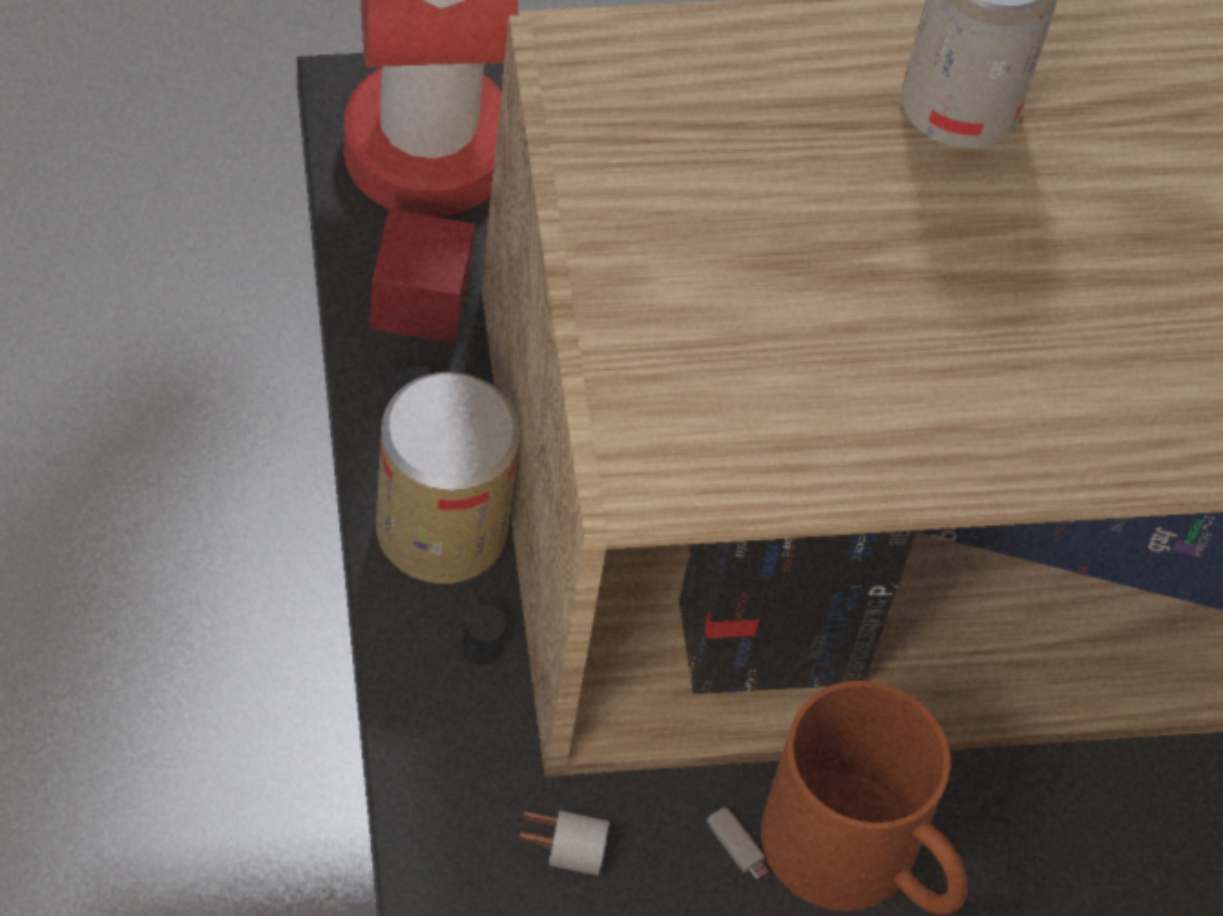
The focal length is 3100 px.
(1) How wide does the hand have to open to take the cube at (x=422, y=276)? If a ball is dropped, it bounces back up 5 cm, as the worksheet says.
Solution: 5 cm
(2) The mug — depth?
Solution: 166 cm
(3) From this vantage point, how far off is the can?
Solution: 163 cm
